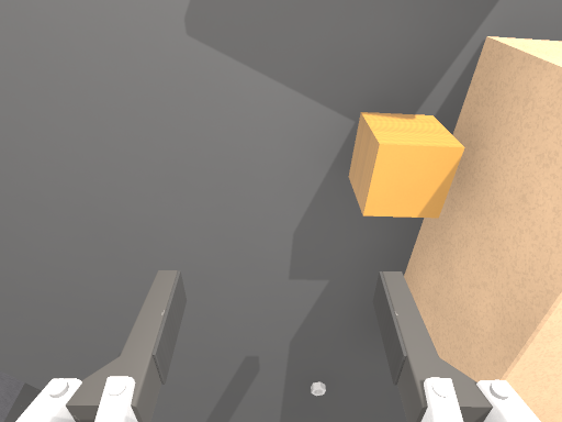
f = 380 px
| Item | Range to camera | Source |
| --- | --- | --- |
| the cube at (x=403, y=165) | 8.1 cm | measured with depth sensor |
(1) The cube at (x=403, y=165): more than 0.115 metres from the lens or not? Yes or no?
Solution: no
